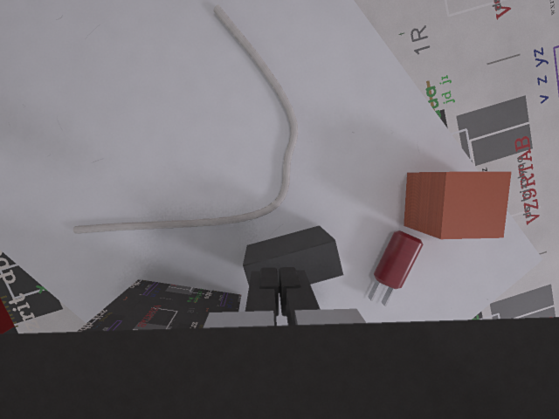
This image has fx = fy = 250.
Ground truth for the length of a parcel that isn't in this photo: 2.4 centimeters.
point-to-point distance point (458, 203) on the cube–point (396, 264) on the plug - 6.1 centimeters
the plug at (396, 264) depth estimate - 19.5 centimeters
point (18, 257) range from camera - 19.2 centimeters
